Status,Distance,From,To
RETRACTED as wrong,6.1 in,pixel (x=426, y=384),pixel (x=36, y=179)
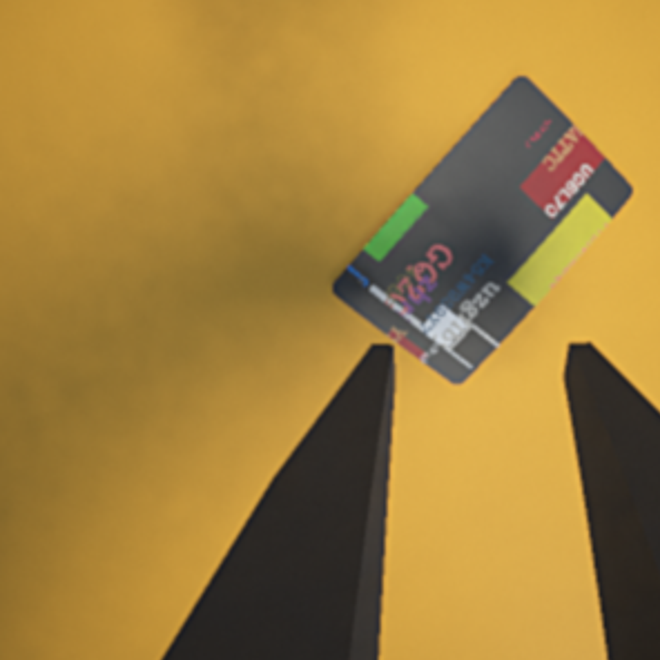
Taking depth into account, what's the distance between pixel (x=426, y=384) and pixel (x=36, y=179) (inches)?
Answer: about 5.5 in
